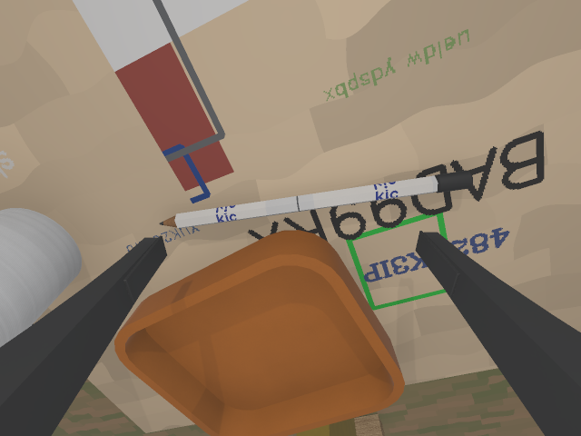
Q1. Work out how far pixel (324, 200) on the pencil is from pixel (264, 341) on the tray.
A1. about 10.3 centimetres

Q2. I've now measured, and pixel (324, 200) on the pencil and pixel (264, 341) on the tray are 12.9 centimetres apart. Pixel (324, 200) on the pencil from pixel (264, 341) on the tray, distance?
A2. 12.9 centimetres

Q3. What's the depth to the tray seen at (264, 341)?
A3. about 21.4 centimetres

